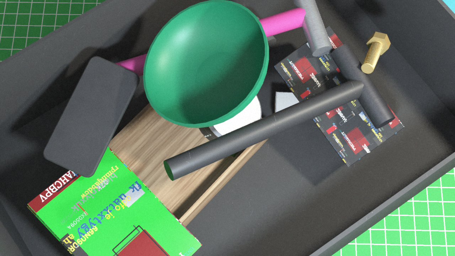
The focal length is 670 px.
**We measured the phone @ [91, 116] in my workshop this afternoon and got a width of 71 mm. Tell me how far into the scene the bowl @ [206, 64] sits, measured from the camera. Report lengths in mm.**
The depth is 844 mm.

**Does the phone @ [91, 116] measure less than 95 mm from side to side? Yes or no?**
yes

